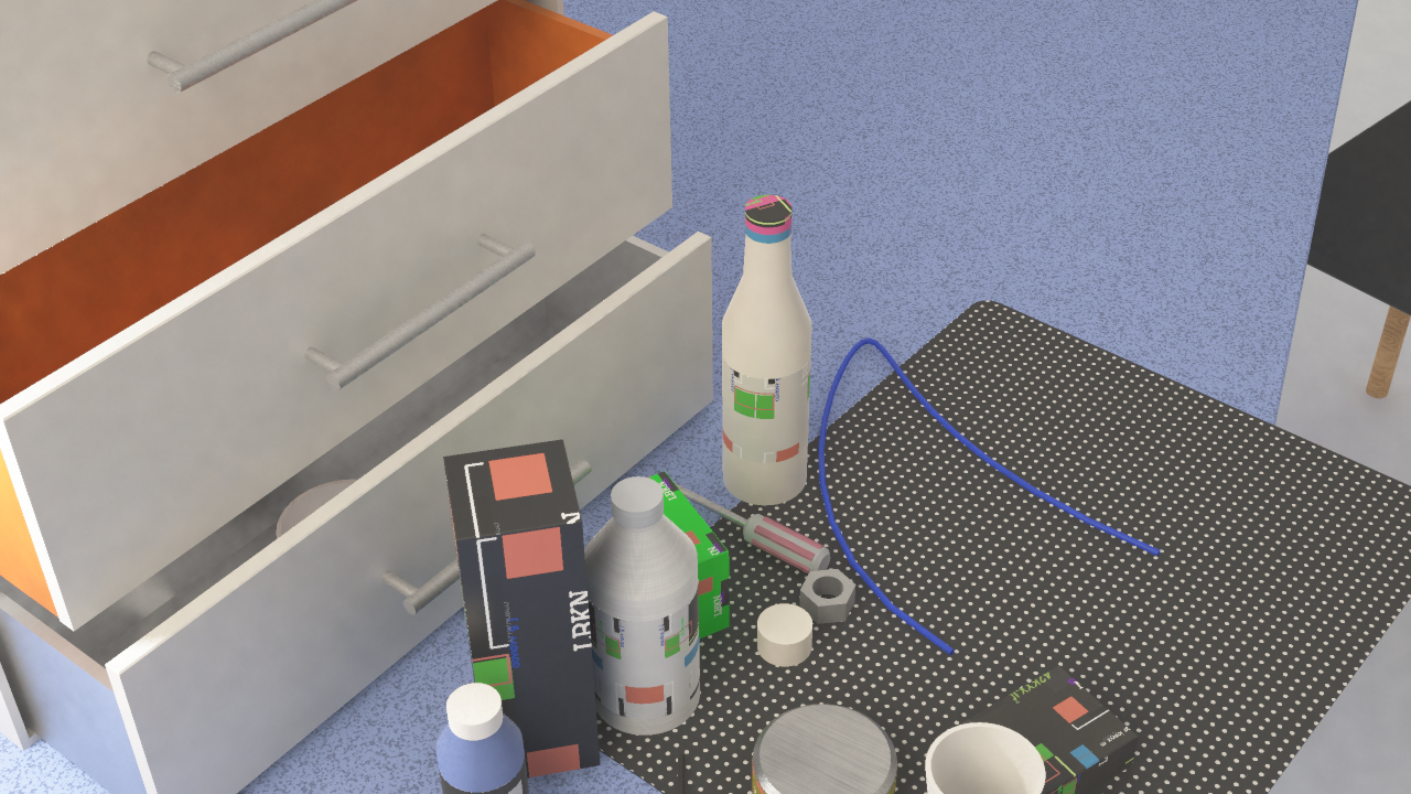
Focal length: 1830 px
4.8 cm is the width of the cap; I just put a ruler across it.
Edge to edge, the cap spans 4.8 cm.
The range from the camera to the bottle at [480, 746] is 140.7 cm.
